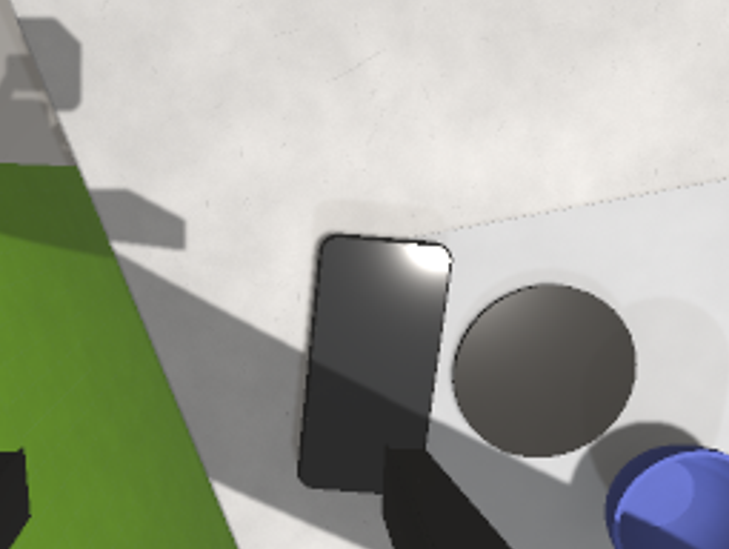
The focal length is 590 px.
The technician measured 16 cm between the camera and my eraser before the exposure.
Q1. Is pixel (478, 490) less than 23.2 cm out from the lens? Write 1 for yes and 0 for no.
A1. 0

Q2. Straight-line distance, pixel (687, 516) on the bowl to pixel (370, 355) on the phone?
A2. 20.8 cm.

